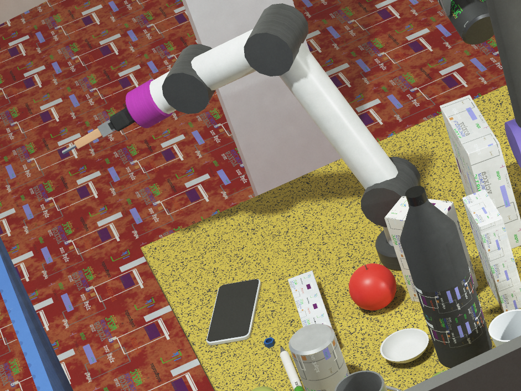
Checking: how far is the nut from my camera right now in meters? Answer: Its depth is about 3.08 m.
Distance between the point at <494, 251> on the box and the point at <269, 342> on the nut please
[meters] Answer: ~0.42 m
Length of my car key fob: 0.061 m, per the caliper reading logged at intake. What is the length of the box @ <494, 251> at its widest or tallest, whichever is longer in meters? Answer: Around 0.2 m, longest side.
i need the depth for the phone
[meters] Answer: About 3.18 m from the camera.
